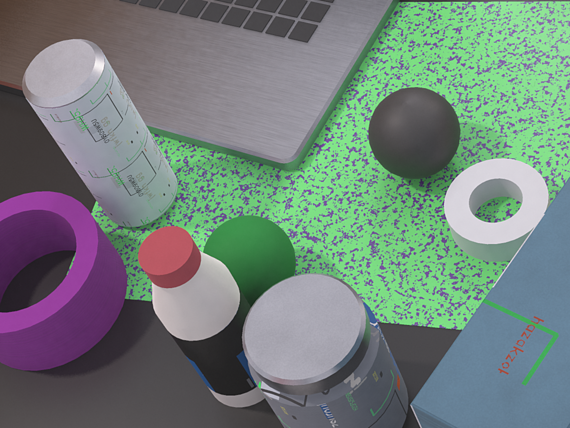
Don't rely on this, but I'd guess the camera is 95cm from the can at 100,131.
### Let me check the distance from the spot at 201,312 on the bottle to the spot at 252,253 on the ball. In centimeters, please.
about 8.2cm

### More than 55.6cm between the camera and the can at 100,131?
yes

